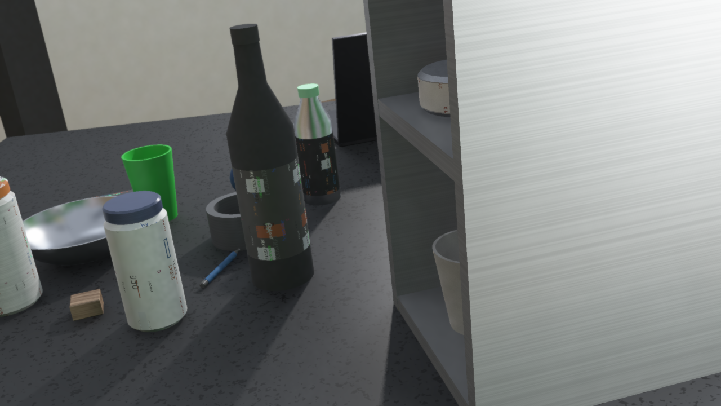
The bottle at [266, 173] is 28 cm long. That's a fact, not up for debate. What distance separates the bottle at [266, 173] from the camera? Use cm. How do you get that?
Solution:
Real size ≈ 28.0 cm (from the question)
Edges: (241, 24), (287, 289)
Size in pixels = √((287 - 241)² + (289 - 24)²) = 269 px
Focal length ≈ 770 px
Distance = focal length · real size / size in pixels = 770 · 28.0 / 269 = 80.1 cm
